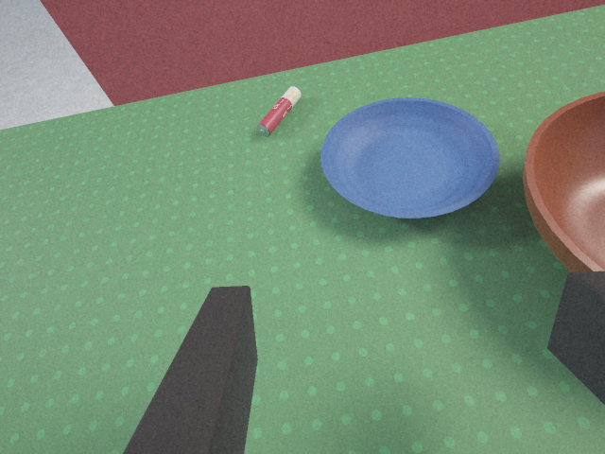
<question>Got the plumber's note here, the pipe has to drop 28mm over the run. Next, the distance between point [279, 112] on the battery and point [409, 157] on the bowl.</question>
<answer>93mm.</answer>
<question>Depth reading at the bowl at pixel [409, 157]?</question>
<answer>191mm.</answer>
